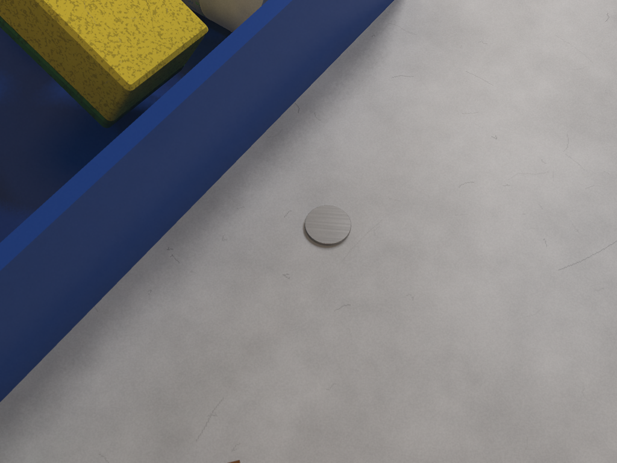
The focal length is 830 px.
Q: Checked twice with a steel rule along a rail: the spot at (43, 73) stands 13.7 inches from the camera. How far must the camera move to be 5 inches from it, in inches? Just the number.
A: 8.7
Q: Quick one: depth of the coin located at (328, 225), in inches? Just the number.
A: 12.3
